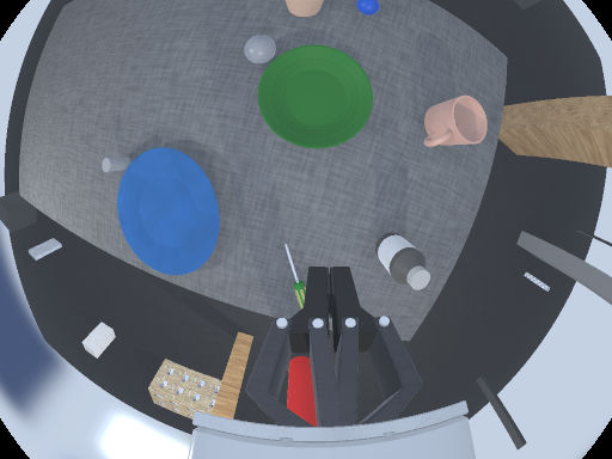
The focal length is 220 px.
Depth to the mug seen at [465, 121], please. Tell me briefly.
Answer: Depth: 280mm.
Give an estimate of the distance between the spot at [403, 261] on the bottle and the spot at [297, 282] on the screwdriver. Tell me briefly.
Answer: The distance is about 183mm.
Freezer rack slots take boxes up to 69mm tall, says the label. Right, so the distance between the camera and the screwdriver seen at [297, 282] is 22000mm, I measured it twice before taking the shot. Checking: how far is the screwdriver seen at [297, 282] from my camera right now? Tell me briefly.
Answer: Roughly 380mm. The 22000mm figure must have the wrong number or unit.
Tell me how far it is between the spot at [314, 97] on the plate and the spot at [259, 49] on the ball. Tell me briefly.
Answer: Close to 112mm.
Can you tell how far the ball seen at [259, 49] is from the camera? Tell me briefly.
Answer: Roughly 240mm.
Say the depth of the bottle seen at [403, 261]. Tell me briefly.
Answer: Close to 284mm.
